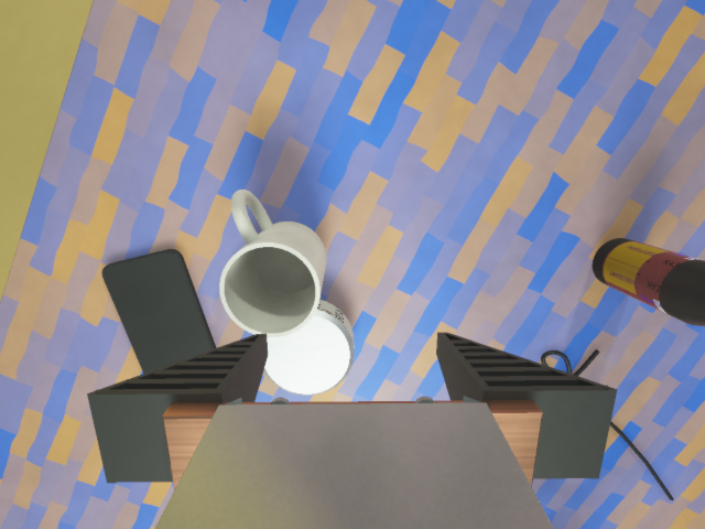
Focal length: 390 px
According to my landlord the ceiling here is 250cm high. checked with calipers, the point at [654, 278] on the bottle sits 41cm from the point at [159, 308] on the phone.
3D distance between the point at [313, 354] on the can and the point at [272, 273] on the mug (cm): 8
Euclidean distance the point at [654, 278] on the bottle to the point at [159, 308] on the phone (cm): 41
